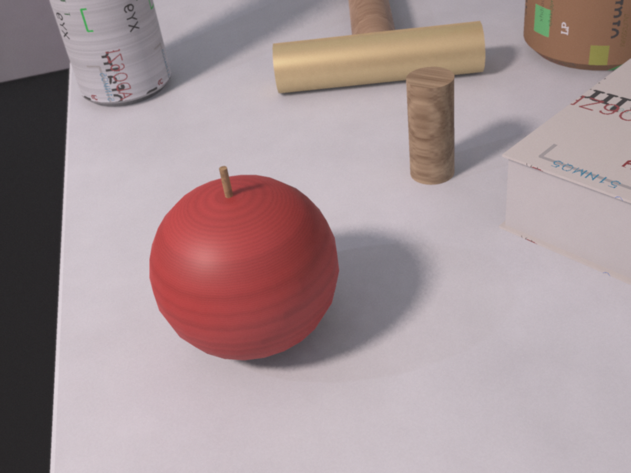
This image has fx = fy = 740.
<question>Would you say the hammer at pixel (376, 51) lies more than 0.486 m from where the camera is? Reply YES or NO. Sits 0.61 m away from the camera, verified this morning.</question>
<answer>YES</answer>
